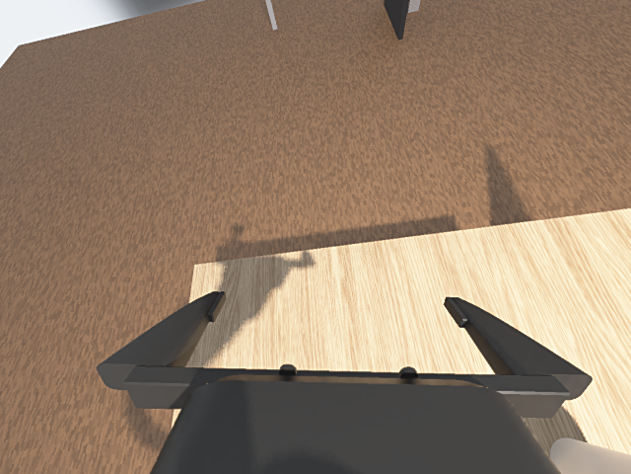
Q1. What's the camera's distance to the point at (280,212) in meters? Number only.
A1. 1.63

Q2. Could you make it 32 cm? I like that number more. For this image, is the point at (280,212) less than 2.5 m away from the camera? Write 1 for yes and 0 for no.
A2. 1

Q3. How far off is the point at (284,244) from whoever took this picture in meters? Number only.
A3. 1.52

